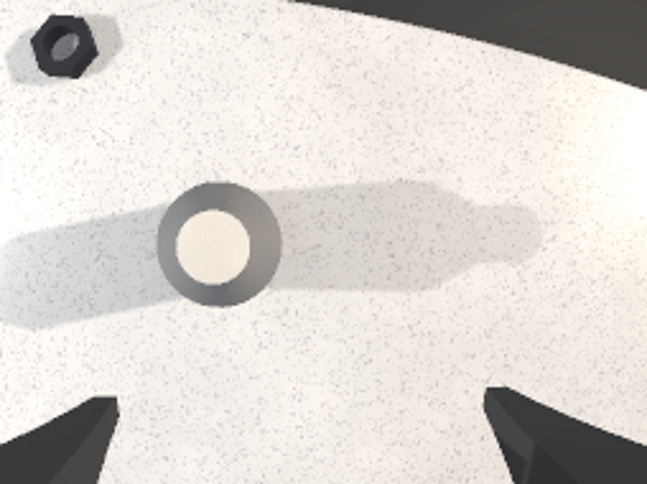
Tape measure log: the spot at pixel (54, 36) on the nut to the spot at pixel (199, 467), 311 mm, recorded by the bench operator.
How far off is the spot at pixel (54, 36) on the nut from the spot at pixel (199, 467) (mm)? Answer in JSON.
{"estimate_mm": 311}
